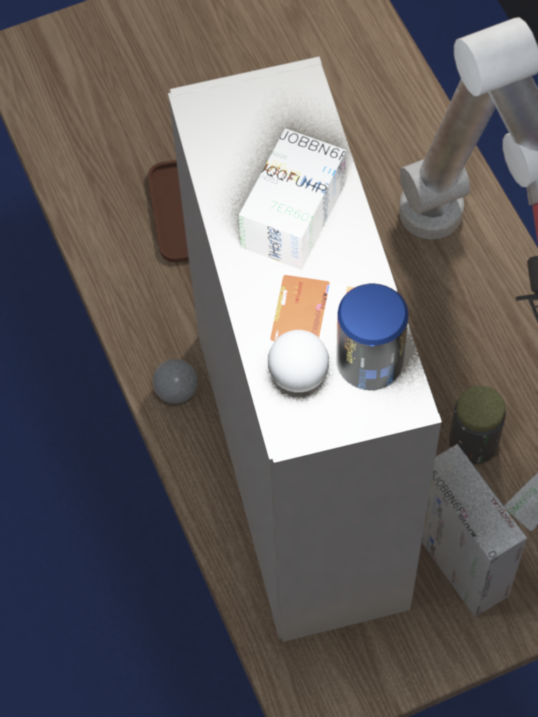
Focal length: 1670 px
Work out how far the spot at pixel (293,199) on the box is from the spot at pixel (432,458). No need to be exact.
about 33 cm
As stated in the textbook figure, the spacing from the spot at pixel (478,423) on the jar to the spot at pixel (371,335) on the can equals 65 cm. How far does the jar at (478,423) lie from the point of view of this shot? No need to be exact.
about 231 cm
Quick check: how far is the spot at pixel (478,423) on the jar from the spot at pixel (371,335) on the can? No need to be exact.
65 cm
